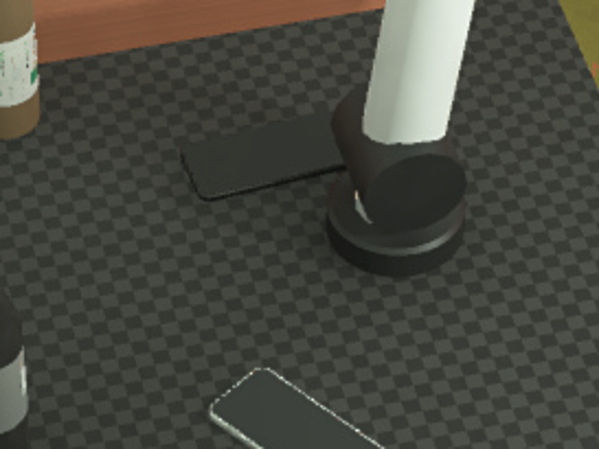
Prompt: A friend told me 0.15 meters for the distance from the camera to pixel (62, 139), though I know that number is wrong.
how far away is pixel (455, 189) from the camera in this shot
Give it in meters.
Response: 2.85 meters

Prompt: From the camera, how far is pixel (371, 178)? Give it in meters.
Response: 2.82 meters

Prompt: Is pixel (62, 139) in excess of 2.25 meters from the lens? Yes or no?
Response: yes

